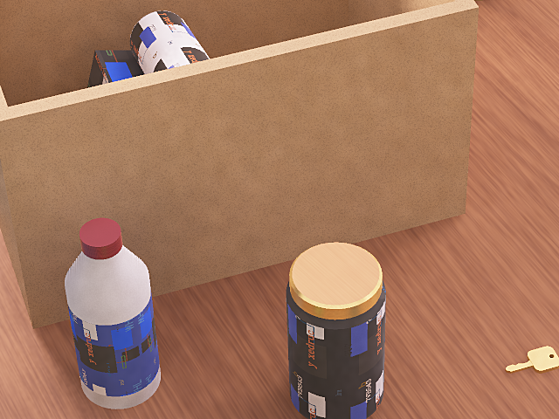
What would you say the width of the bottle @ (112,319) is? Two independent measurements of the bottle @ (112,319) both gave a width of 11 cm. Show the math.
True size ~ 11.0 cm (as stated)
Answer: 11.0 cm
